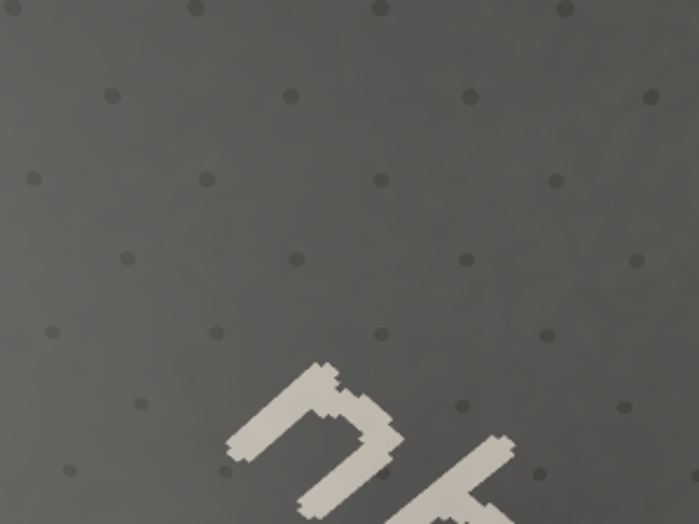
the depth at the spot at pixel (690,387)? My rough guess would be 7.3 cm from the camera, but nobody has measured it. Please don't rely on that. 9.1 cm
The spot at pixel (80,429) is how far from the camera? 9.5 cm
